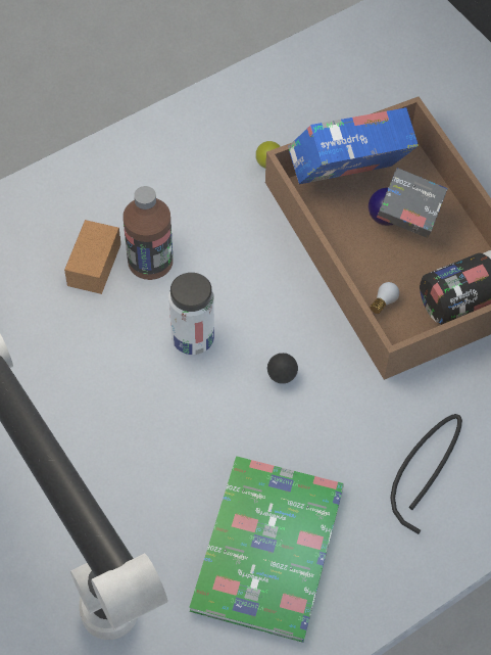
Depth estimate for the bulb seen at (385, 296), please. 1.9 metres
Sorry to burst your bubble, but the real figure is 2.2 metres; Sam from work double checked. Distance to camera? 2.2 metres
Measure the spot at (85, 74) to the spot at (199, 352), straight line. 1.94 metres
